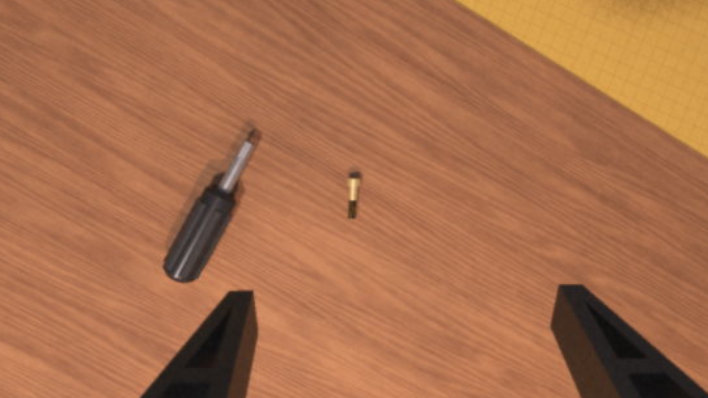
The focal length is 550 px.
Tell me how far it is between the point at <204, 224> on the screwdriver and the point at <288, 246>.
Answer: 51 millimetres
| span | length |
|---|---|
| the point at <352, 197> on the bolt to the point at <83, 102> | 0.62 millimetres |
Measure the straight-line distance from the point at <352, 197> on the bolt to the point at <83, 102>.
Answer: That 0.62 millimetres doesn't fit this picture. I'd estimate 160 millimetres.
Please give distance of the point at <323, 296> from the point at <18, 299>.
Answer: 174 millimetres
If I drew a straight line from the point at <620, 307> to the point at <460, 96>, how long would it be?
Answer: 167 millimetres
